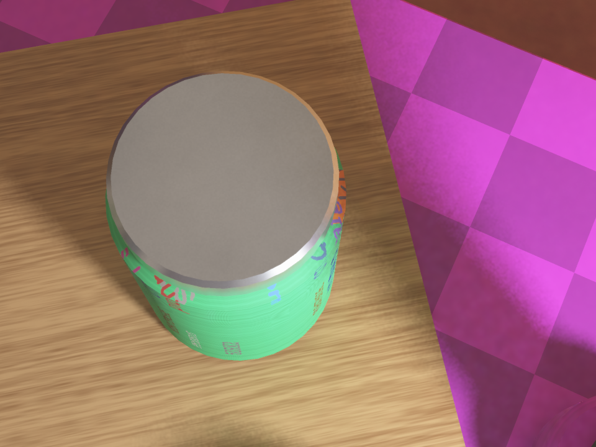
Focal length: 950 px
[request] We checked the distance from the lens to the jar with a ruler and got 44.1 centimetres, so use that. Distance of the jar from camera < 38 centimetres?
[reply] No.
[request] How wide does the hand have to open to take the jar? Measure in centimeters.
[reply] 11.5
